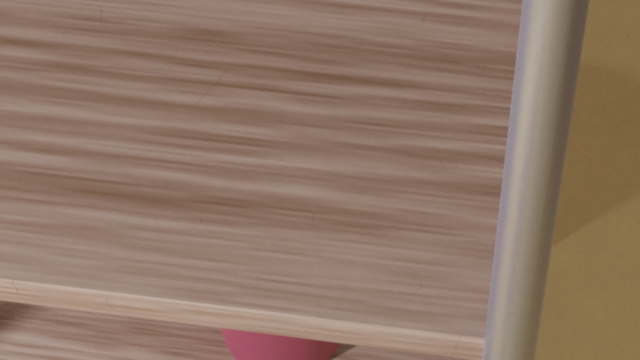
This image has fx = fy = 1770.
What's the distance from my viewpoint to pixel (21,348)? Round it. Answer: around 83 centimetres
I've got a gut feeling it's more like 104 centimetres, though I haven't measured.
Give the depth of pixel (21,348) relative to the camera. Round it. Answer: around 83 centimetres
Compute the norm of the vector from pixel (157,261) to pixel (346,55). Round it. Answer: around 9 centimetres
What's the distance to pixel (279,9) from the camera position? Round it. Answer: around 52 centimetres
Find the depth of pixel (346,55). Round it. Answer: around 51 centimetres
